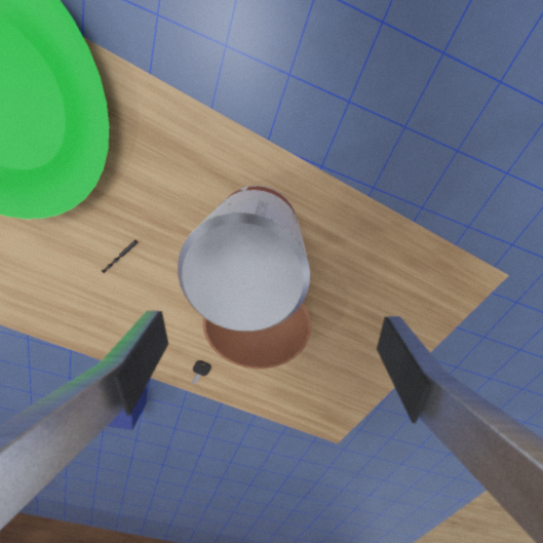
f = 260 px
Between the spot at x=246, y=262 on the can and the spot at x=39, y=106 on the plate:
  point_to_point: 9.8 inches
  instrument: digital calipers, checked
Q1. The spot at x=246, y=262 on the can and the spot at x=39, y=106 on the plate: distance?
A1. 9.8 inches

